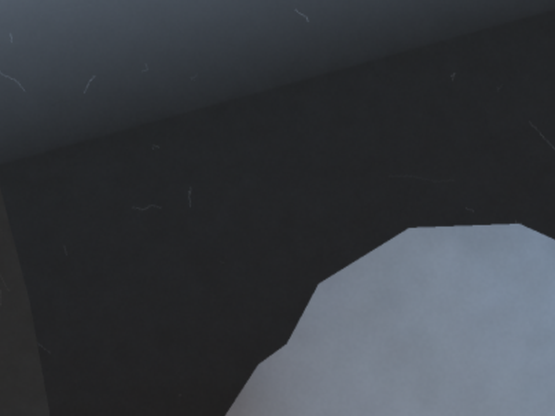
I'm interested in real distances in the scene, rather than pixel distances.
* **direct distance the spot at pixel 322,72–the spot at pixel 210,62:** 1.7 centimeters
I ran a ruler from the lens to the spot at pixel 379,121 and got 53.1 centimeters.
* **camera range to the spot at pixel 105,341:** 52.9 centimeters
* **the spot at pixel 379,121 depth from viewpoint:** 53.1 centimeters
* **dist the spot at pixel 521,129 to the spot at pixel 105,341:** 7 centimeters
